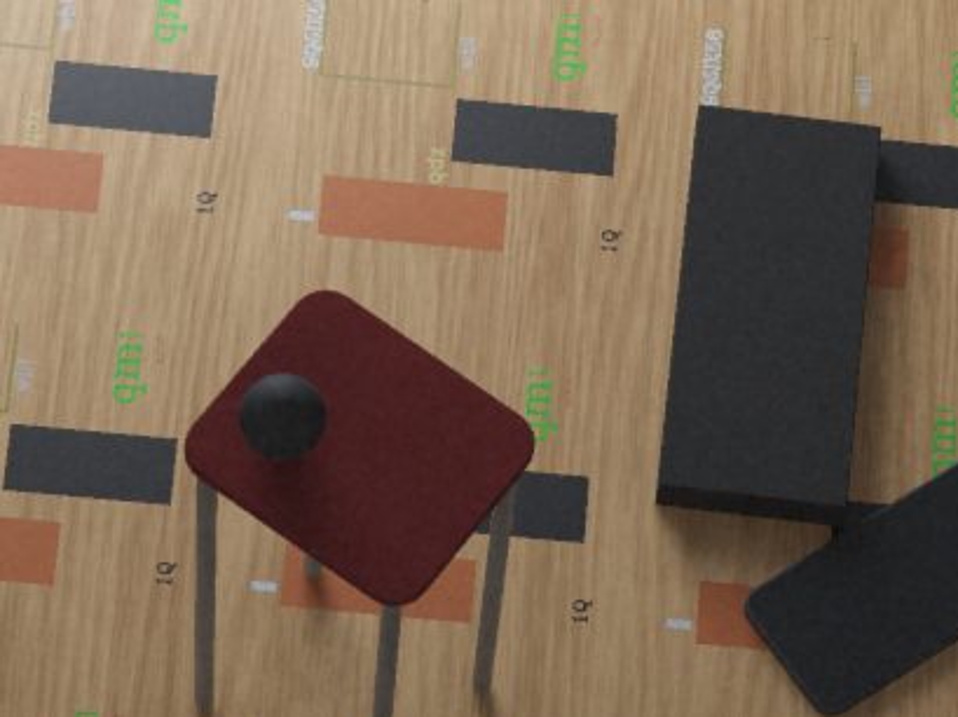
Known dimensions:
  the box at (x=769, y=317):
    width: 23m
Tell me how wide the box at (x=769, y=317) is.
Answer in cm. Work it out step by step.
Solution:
23m can't be right, so I'll go by the picture.
Distance from the camera ≈ 294.5 cm
Edges: (678, 305), (862, 325)
Size in the image = √((862 - 678)² + (325 - 305)²) = 185 px
Focal length ≈ 5970 px
Real size = distance from the camera × size in the image / focal length = 294.5 × 185 / 5970 = 9.1 cm
